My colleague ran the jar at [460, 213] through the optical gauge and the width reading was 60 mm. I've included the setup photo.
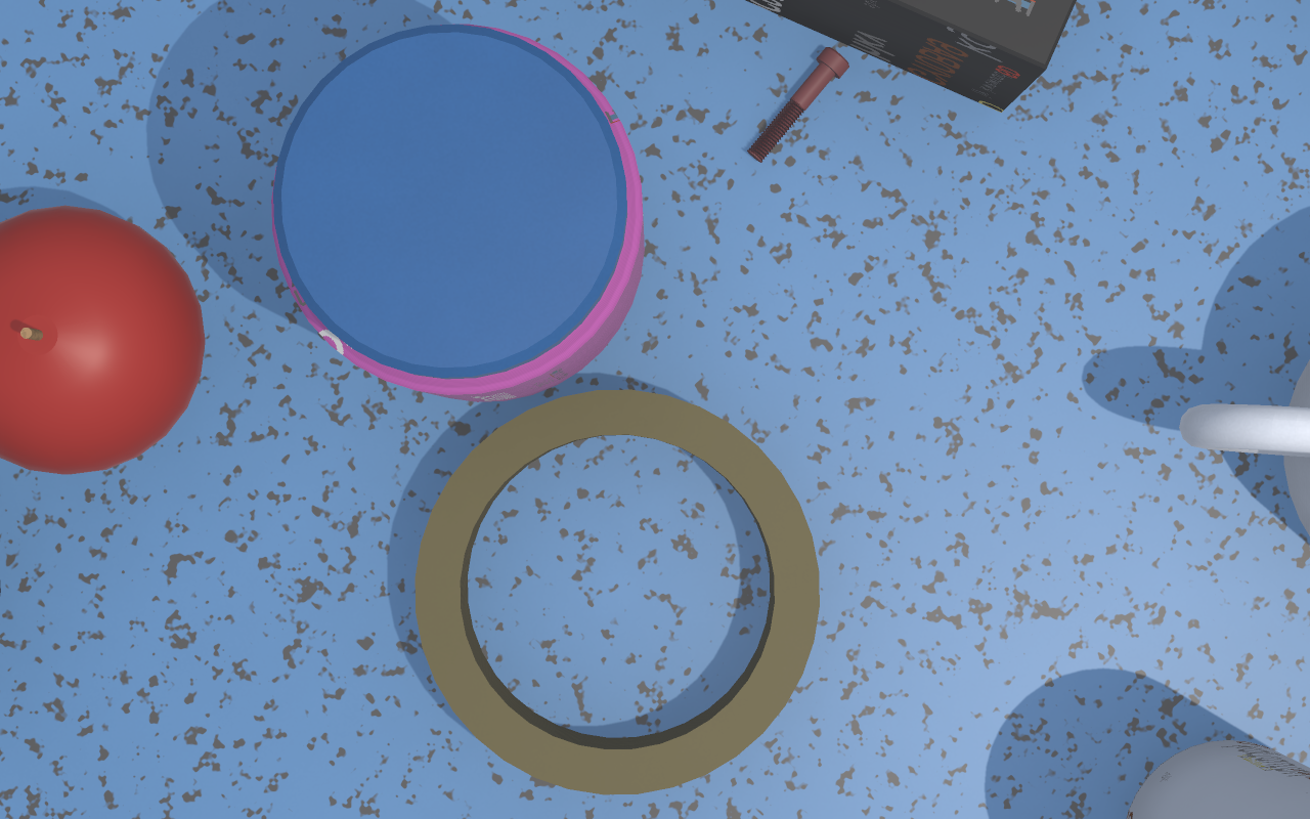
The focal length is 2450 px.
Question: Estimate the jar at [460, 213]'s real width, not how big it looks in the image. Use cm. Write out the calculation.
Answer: Actual size: about 6.0 cm, as given
There's nothing to calculate: the width is 6.0 cm.
